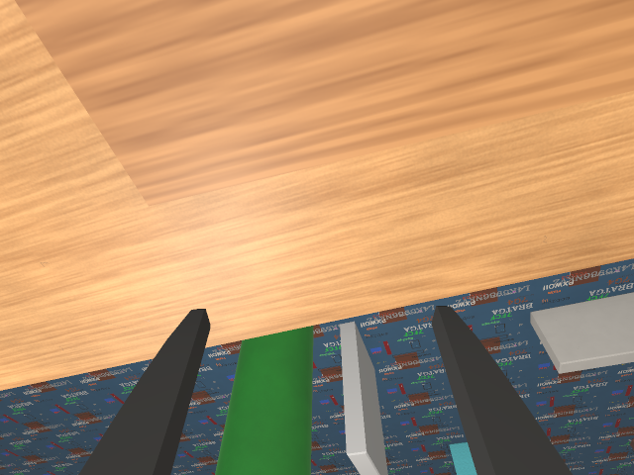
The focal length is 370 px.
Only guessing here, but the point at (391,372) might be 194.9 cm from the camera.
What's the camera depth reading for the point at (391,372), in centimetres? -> I'd estimate 165.3 cm.
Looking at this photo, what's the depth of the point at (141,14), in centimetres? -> It's roughly 8.7 cm from the lens.
